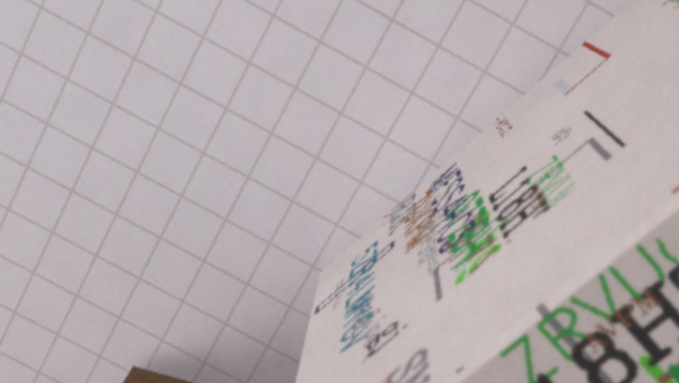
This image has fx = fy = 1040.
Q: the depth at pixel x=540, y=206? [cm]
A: 11.5
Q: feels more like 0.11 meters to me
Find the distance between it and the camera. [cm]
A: 11.5
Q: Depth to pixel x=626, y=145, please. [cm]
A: 11
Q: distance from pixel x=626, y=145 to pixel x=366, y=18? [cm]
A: 6.9
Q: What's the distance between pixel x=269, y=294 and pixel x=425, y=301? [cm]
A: 6.6
